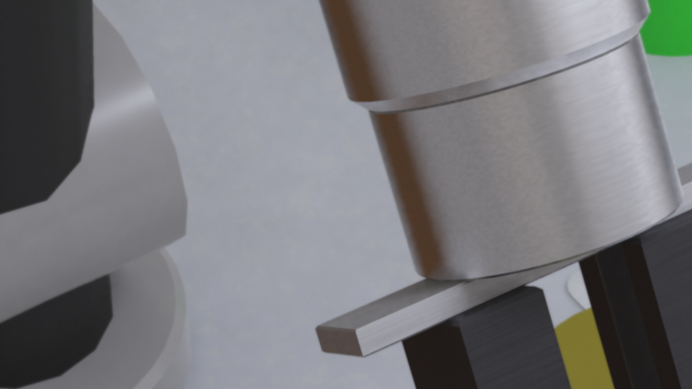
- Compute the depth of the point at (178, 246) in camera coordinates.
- 101.4 centimetres
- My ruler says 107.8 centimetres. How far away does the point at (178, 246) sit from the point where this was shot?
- 107.8 centimetres
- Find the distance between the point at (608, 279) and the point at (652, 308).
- 1.4 centimetres
